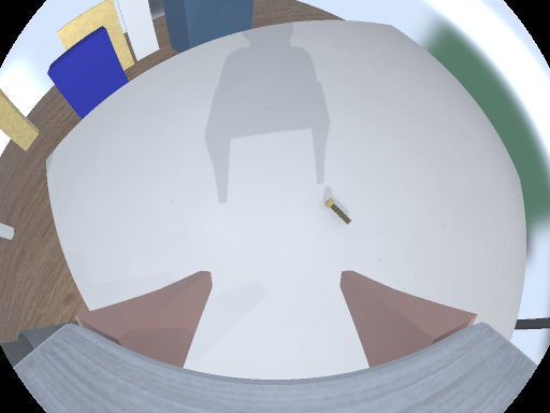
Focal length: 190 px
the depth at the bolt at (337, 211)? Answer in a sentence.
The range from the camera to the bolt at (337, 211) is 14.5 cm.
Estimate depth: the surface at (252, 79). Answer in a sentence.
Along the camera's viewing axis, the surface at (252, 79) is 18.6 cm out.
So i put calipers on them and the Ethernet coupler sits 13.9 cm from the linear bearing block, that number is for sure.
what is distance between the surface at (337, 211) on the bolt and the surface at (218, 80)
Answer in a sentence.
The distance from the surface at (337, 211) on the bolt to the surface at (218, 80) is 19 cm.
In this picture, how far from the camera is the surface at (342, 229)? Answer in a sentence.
In camera coordinates, the surface at (342, 229) has a depth of 14.7 cm.
